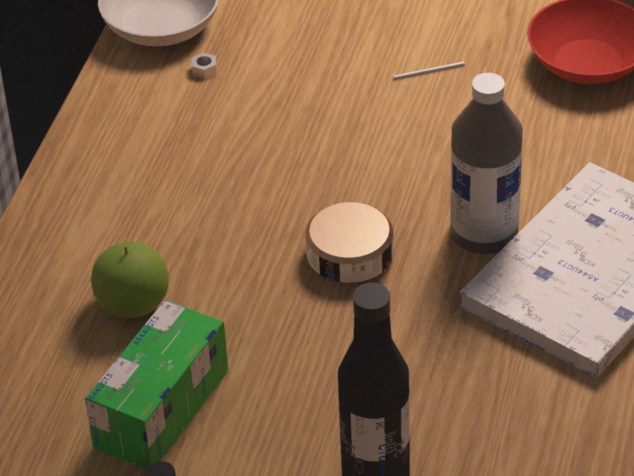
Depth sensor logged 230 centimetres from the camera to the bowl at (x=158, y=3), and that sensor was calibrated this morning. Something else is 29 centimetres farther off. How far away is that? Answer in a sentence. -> Going by the figure you gave, it's 259 centimetres.
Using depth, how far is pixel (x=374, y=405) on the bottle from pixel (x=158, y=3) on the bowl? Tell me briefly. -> Straight line: 73 centimetres.
